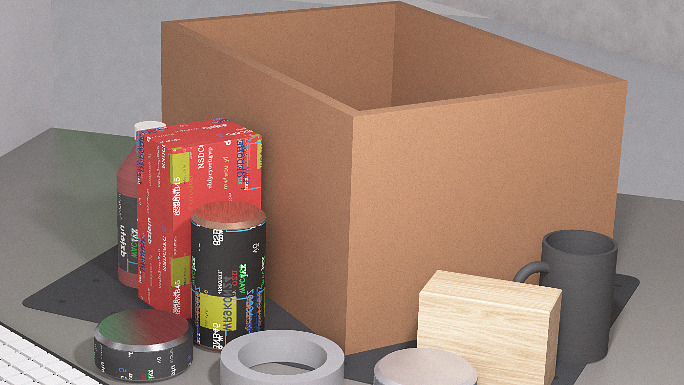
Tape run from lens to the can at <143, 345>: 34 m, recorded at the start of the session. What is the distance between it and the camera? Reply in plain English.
About 1.22 m, going by the photo. Is 34 m a typo?
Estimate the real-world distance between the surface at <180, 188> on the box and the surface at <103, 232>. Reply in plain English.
It's about 0.28 m.
